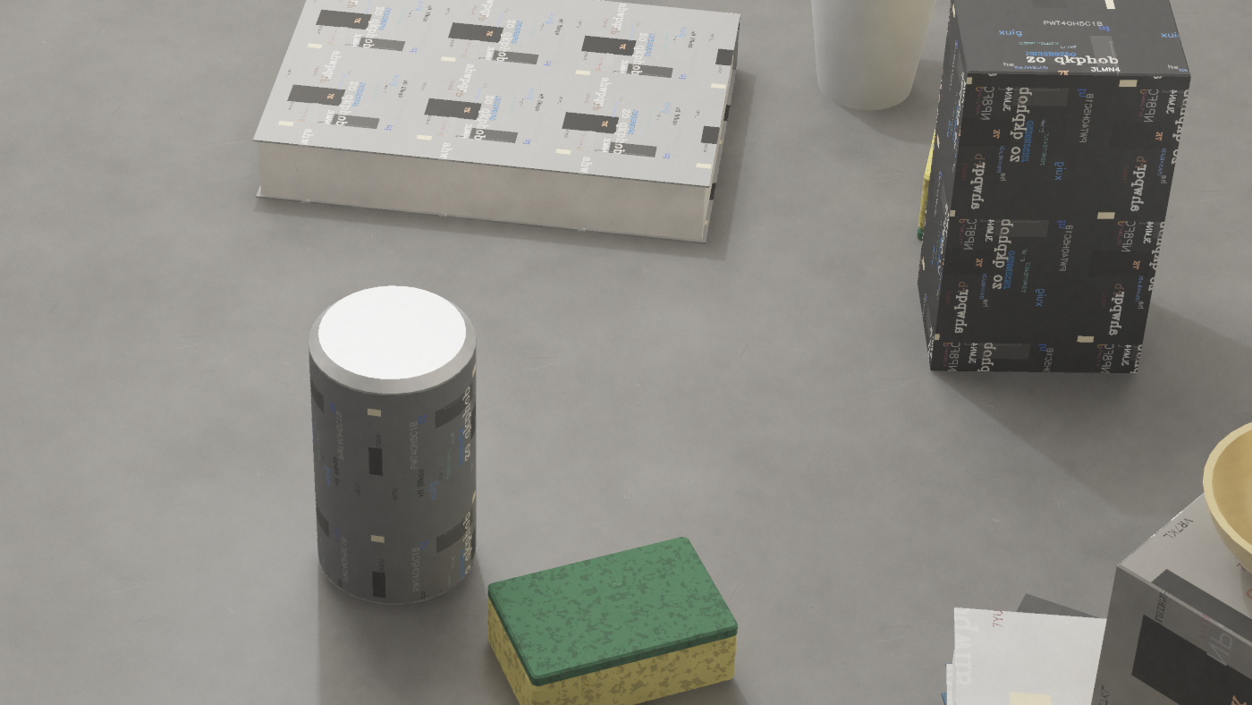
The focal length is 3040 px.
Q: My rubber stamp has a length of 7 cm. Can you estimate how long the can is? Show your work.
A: Depth: about 123.1 cm
Edge pixels: (392, 286), (392, 604)
Size in the image = 604 - 286 = 318 px
Real size = depth * size in the image / focal length = 123.1 * 318 / 3040 = 12.9 cm
